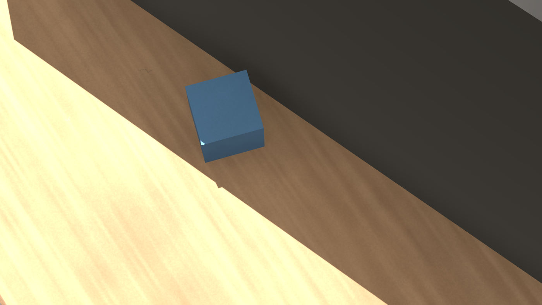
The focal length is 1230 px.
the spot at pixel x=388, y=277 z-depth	53.5 cm
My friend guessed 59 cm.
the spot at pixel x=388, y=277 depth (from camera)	53.5 cm
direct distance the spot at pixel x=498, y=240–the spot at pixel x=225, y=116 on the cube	12.7 cm
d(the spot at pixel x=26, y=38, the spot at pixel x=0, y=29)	1.3 cm
